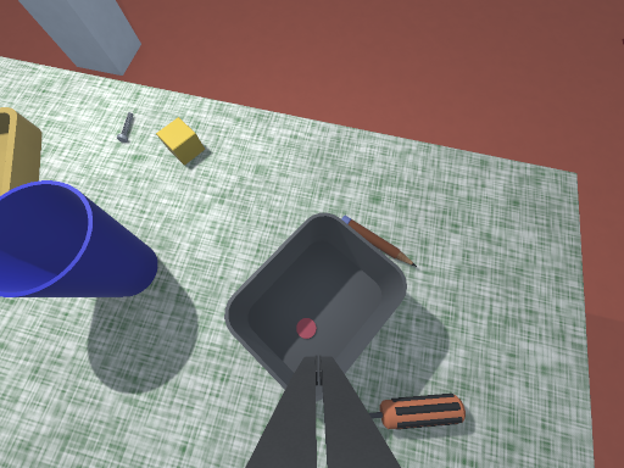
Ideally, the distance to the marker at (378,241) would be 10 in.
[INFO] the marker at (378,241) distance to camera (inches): 12
